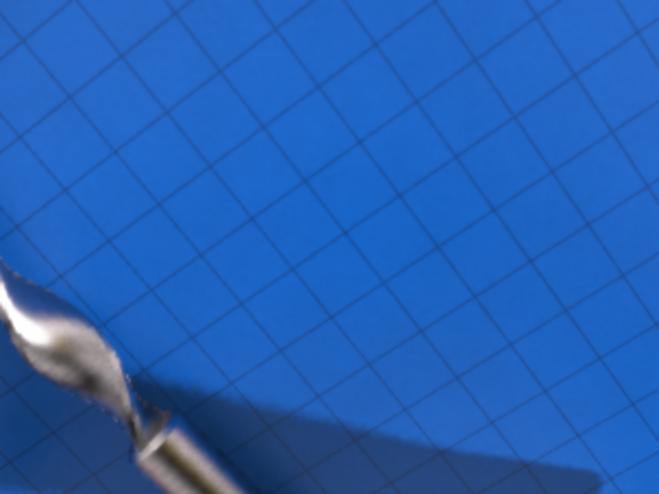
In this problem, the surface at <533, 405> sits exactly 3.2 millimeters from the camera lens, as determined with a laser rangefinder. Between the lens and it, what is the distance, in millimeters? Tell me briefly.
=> That 3.2 millimeters doesn't fit this picture. I'd estimate 133 millimeters.
